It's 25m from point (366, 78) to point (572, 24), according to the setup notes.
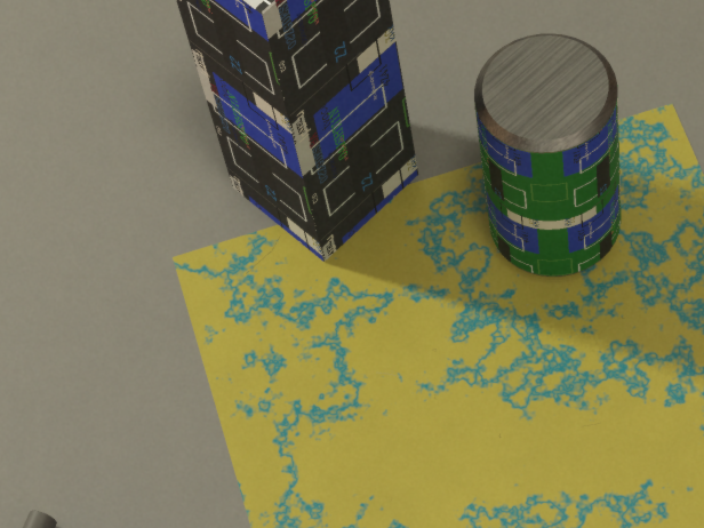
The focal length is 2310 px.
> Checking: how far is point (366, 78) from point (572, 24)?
It looks closer to 0.181m, so I'd double-check that 25m.
